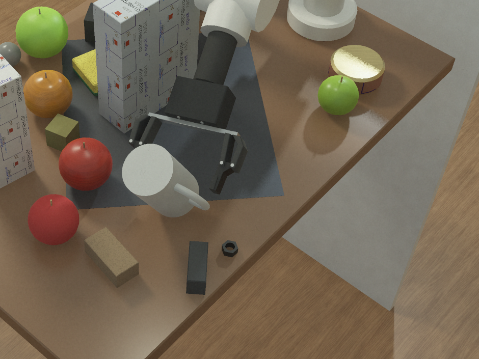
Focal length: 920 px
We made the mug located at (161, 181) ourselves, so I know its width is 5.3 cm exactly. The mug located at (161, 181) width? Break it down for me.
Real size = 5.3 cm (as stated)
No estimate is needed, so the answer is 5.3 cm.
